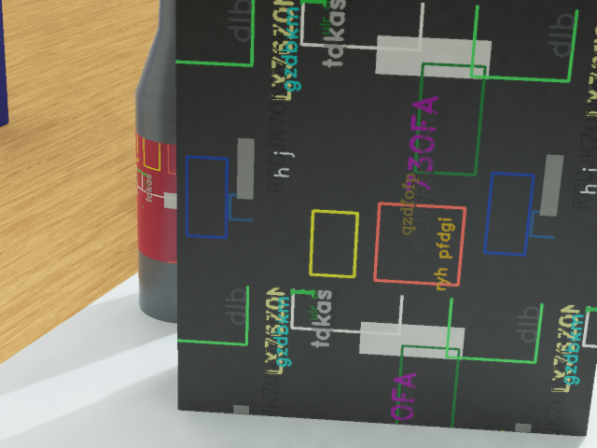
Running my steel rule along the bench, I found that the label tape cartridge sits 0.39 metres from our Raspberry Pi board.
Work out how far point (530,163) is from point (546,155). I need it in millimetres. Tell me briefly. ~8mm
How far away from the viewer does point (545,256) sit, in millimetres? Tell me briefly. 606mm.
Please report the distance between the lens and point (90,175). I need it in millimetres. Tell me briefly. The depth is 3046mm.
